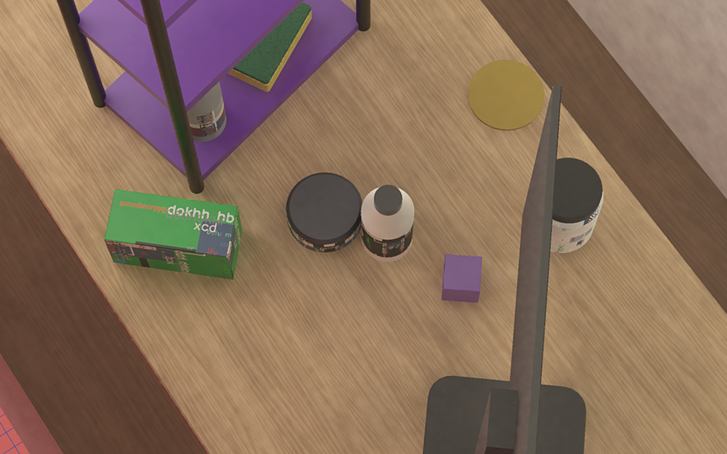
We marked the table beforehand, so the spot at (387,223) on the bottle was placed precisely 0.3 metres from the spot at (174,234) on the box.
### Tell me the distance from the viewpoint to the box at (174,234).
2.47 metres.

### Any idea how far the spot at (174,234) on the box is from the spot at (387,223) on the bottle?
0.3 metres.

